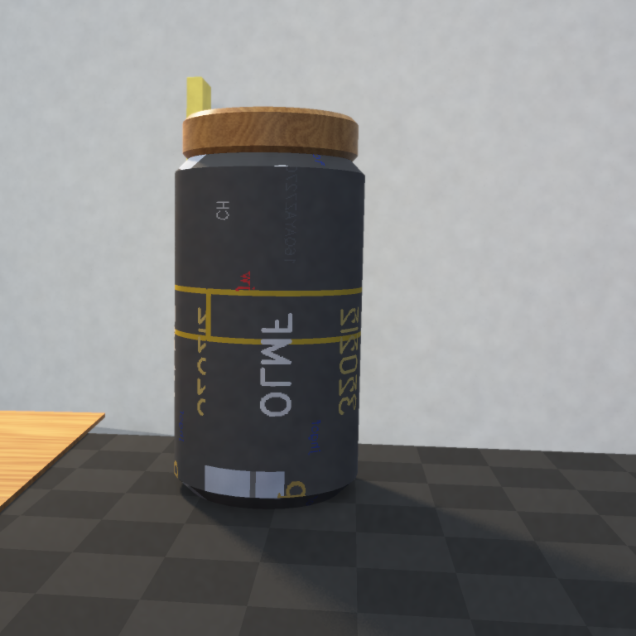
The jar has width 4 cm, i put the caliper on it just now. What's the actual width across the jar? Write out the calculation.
Physical span: about 4.0 cm (from the question)
So the width is 4.0 cm.
